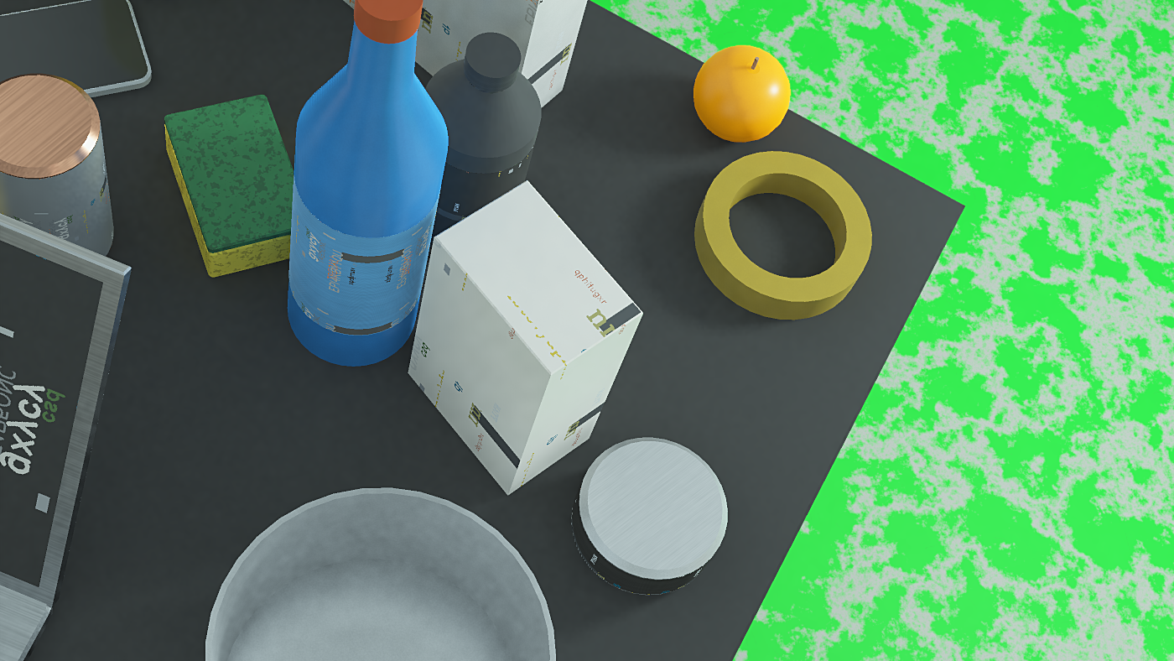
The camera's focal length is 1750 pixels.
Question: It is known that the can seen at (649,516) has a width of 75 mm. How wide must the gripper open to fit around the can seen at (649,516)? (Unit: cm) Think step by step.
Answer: True size ~ 7.5 cm (from the question)
Answer: 7.5 cm
